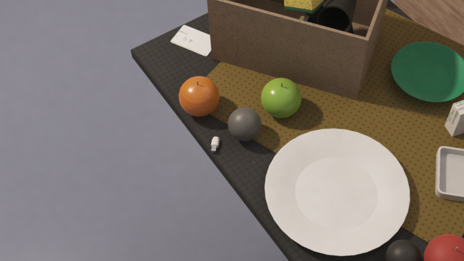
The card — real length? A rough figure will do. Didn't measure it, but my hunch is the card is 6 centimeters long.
approximately 8 centimeters
